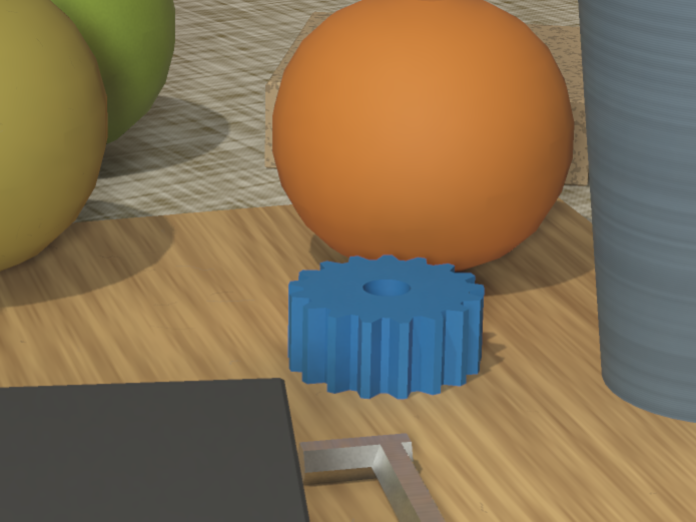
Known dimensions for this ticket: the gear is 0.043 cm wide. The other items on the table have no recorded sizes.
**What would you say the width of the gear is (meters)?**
I think there's been a mix-up: it looks like 0.043 m, not 0.043 cm.

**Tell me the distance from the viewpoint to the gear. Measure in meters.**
approx. 0.463 m

